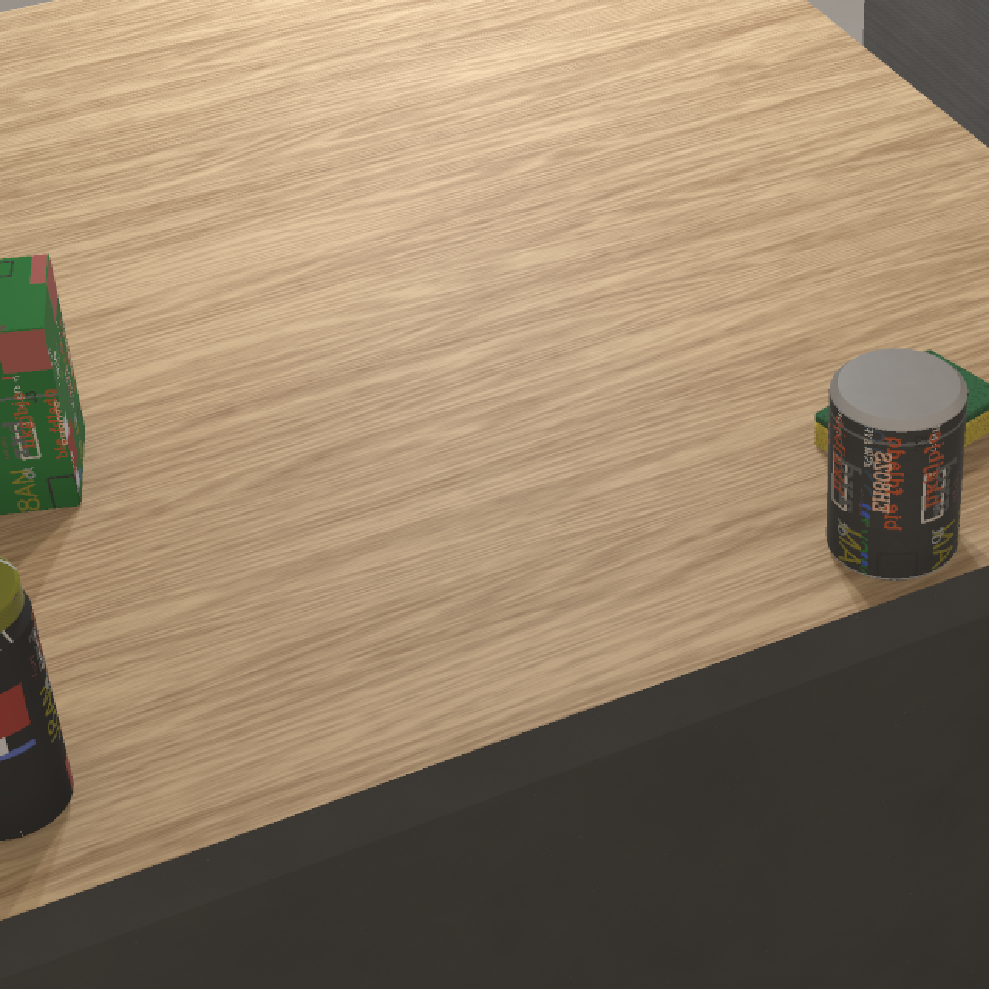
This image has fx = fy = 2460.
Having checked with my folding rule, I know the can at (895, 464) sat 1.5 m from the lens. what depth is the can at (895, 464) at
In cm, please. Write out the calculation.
Depth ≈ 150.0 cm, as given
So the depth is 150.0 cm.
